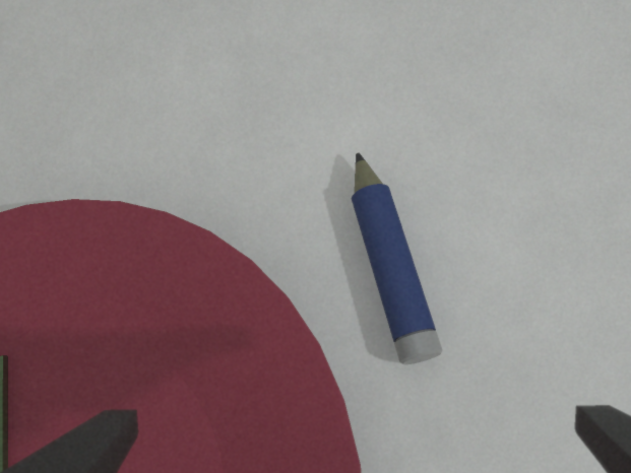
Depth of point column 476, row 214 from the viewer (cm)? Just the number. 25
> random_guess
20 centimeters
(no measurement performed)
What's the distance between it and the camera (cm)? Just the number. 25
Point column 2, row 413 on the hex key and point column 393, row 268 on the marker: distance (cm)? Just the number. 17
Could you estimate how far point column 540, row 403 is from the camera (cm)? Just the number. 22
